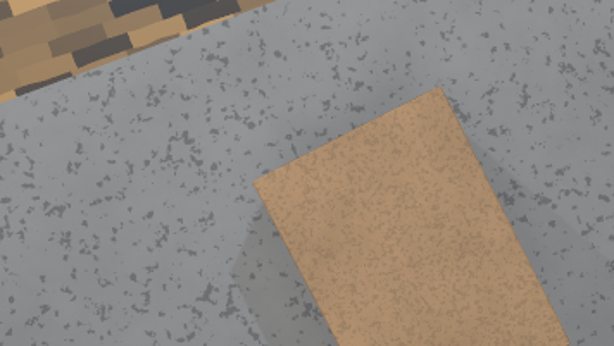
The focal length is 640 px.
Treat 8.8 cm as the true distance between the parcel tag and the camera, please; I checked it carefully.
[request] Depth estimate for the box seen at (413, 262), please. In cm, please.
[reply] Roughly 31.1 cm.
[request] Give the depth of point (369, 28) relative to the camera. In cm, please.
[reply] Roughly 39.9 cm.
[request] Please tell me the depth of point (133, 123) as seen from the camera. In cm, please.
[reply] Roughly 41.6 cm.
